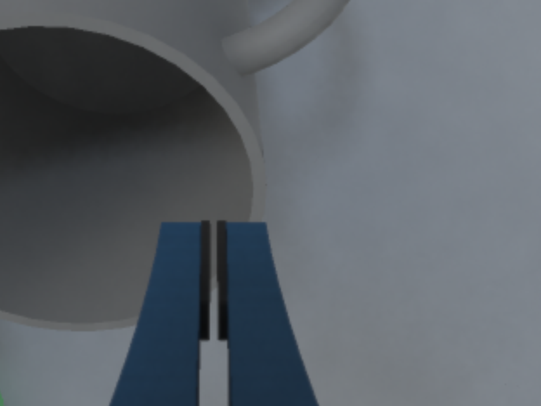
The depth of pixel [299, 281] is 34.3 cm.
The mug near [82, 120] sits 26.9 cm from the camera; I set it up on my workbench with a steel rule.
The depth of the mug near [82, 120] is 26.9 cm.
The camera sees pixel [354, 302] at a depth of 35.4 cm.
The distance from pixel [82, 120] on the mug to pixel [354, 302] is 15.2 cm.
